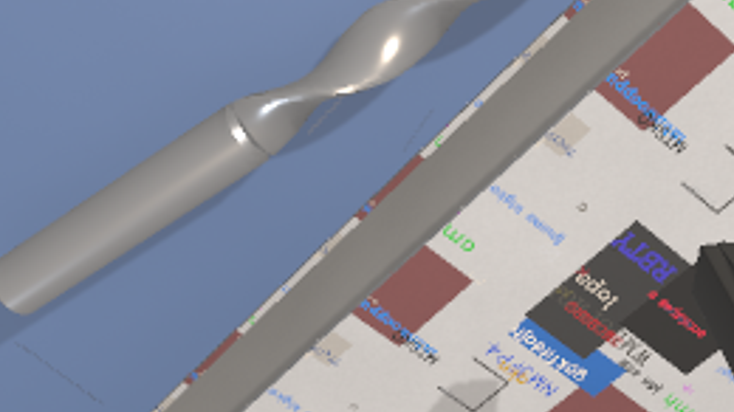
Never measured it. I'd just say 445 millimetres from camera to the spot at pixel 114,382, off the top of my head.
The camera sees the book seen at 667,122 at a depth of 150 millimetres.
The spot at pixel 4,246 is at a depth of 198 millimetres.
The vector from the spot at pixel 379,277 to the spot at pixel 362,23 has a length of 41 millimetres.
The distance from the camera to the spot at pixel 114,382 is 216 millimetres.
